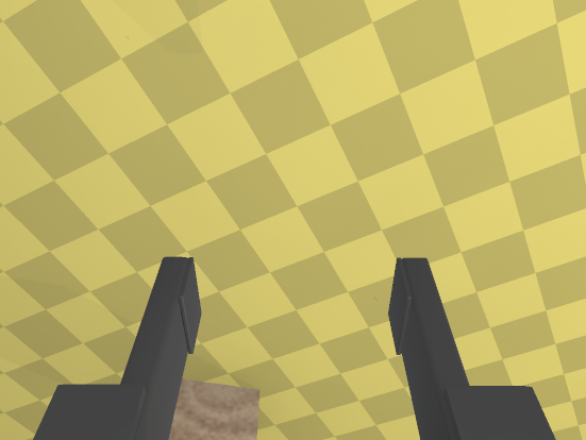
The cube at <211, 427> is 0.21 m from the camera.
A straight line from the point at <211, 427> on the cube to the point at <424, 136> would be 0.15 m long.
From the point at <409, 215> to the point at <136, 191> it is 0.09 m.
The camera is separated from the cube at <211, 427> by 0.21 m.
